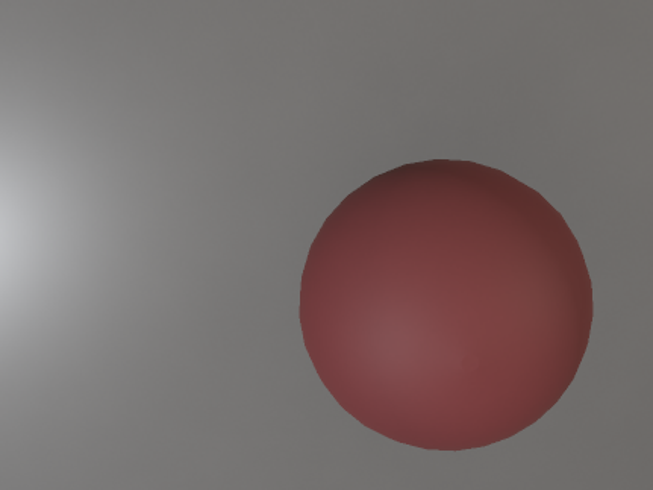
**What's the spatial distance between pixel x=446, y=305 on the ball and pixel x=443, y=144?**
About 59 mm.

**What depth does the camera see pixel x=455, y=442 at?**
116 mm, roughly.

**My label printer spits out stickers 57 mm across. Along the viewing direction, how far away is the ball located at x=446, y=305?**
The depth is 104 mm.

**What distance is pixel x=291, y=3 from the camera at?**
145 mm, roughly.

